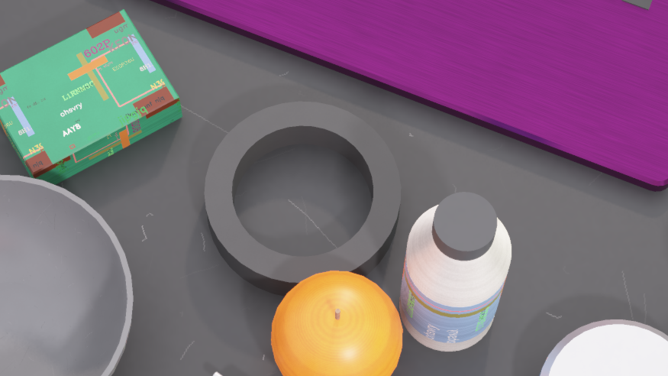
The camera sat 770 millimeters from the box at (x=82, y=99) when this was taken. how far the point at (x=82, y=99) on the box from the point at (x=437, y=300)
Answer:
193 millimeters
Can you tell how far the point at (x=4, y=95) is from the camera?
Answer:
771 millimeters
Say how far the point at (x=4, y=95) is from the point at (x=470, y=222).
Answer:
235 millimeters
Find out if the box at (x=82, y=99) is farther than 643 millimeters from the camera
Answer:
Yes
